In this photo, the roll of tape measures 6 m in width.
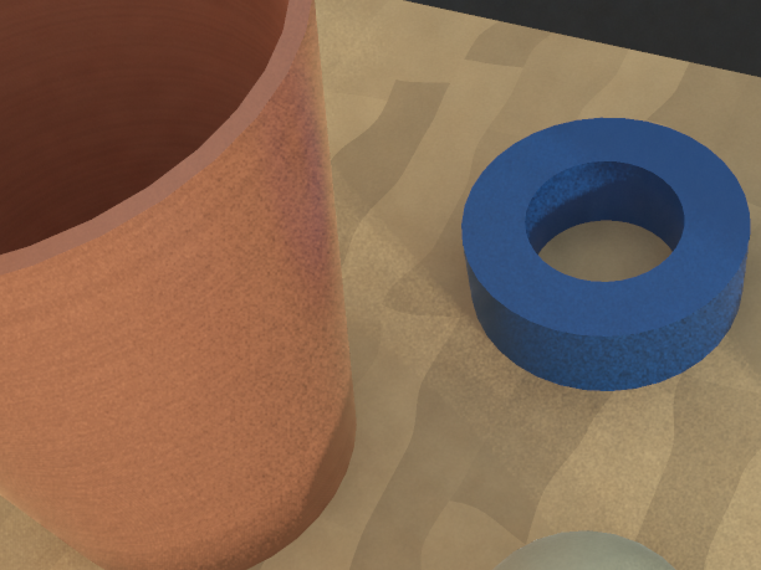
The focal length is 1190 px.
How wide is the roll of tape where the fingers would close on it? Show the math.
6 m can't be right, so I'll go by the picture.
Distance from the camera ≈ 23.4 cm
Edge pixels: (464, 254), (746, 254)
Apparent size = 746 - 464 = 282 px
True size = distance from the camera · apparent size / focal length = 23.4 · 282 / 1190 = 5.5 cm
